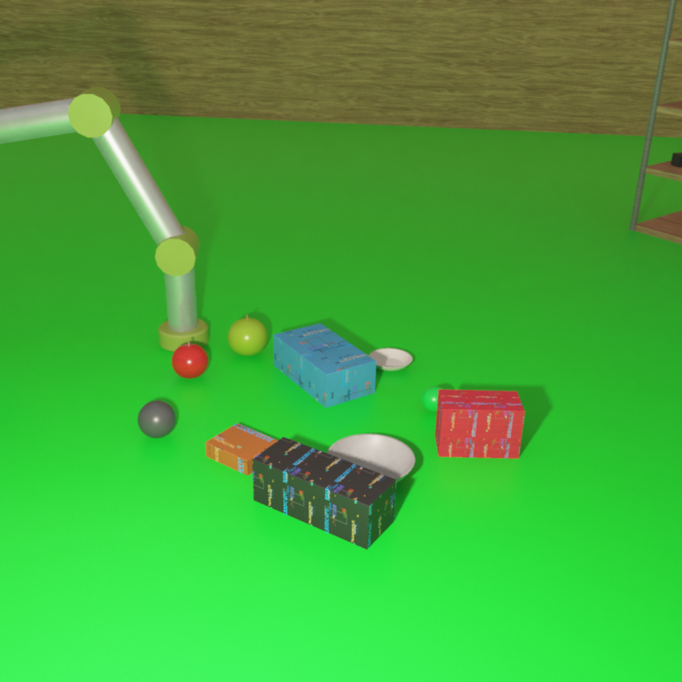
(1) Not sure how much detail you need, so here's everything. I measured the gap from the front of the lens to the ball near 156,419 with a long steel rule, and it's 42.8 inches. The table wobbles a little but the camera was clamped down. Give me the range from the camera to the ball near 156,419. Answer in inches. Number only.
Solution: 42.8
